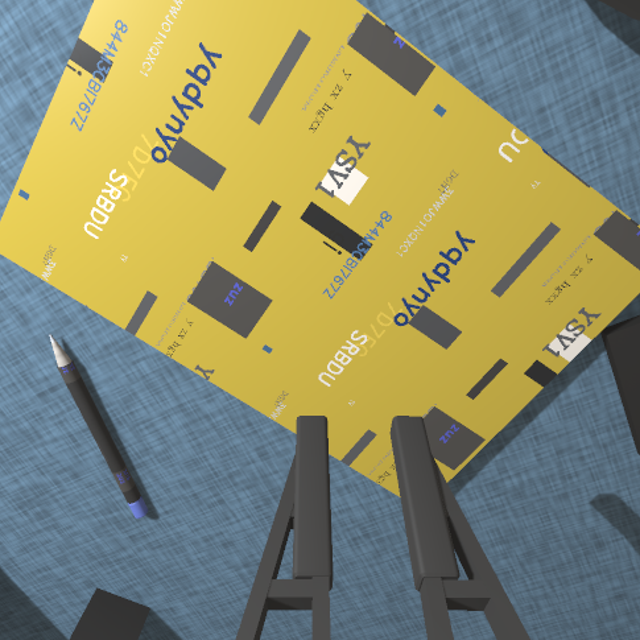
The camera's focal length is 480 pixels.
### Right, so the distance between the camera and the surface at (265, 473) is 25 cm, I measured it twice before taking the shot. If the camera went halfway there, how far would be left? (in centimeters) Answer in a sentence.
Going by the figure you gave, it's 12.5 cm.

